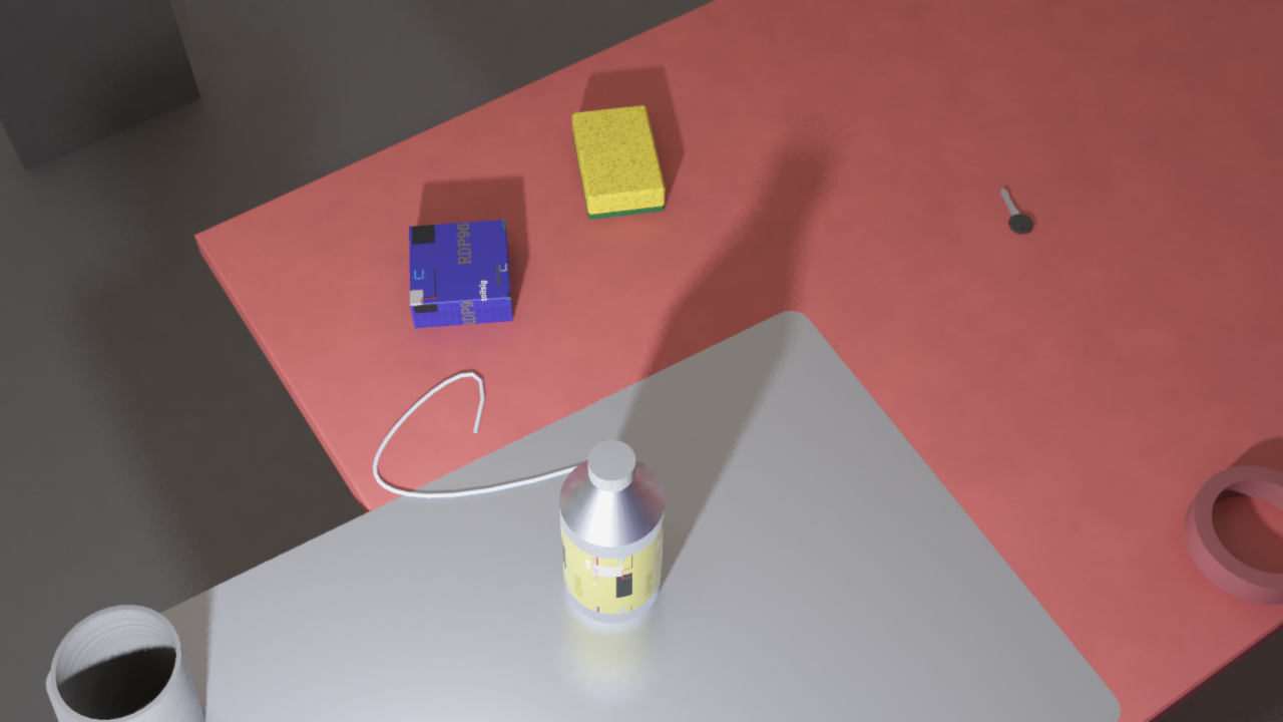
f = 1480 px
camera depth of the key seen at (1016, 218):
49.3 in.
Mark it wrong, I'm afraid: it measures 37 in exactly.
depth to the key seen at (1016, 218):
37 in.
